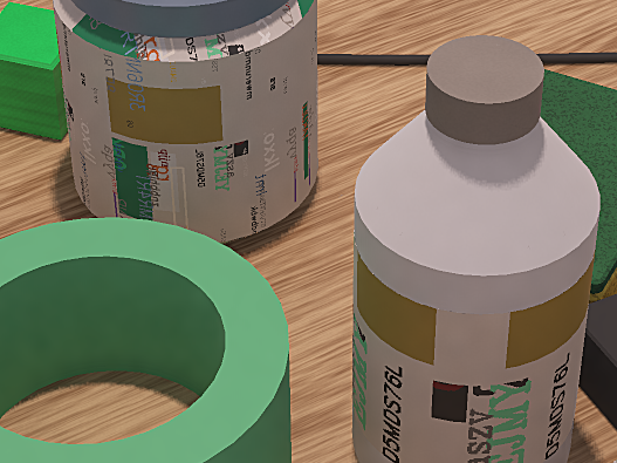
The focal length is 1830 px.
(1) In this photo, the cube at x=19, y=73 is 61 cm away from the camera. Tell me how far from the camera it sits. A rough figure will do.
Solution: 61 cm
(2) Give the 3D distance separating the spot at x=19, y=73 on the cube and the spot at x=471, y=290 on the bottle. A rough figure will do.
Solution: 23 cm
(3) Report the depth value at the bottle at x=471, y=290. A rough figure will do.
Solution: 44 cm
